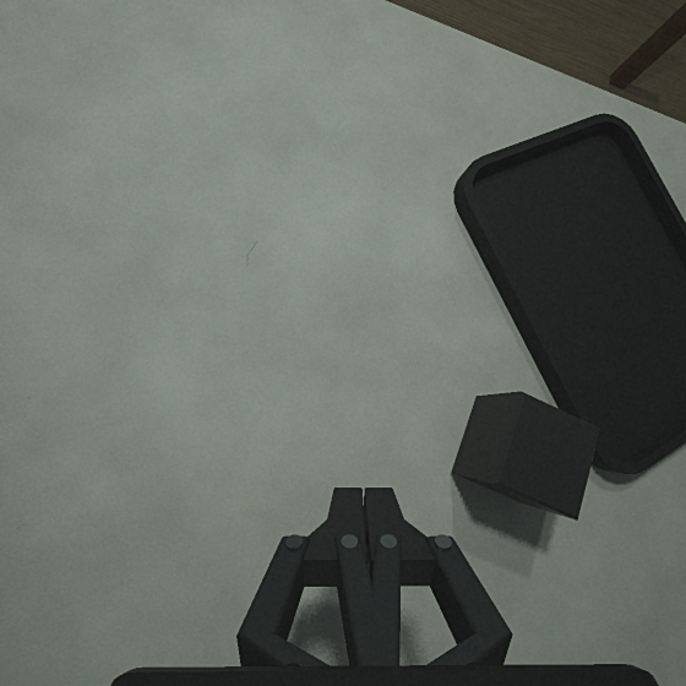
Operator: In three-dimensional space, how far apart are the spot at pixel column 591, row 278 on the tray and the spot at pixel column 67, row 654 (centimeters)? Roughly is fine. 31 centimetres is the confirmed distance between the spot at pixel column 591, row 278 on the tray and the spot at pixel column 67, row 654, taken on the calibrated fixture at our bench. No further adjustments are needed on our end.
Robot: 31 centimetres
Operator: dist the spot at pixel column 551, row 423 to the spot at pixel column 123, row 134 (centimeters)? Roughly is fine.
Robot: 24 centimetres
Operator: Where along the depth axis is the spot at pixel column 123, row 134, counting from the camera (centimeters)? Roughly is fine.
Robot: 21 centimetres
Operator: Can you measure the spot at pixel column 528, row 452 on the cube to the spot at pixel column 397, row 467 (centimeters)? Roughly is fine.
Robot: 6 centimetres
